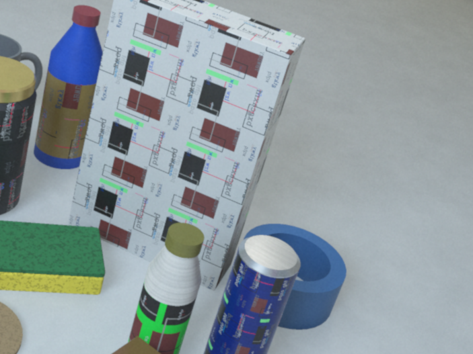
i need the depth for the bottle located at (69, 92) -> 0.896 m.
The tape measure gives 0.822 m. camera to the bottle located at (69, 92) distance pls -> 0.822 m.
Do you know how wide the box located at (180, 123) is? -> 0.161 m.
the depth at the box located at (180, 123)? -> 0.696 m.
